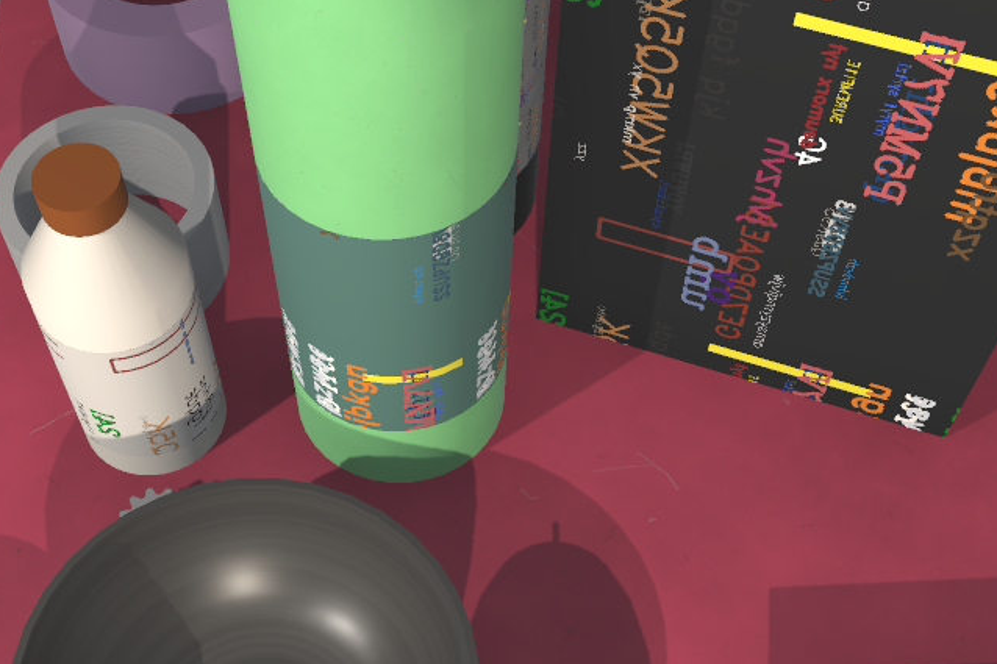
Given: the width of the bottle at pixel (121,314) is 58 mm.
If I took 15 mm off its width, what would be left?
43 mm.

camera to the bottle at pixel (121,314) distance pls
About 518 mm.

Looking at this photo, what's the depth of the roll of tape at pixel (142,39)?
About 662 mm.

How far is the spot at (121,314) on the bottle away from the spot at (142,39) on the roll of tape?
About 206 mm.

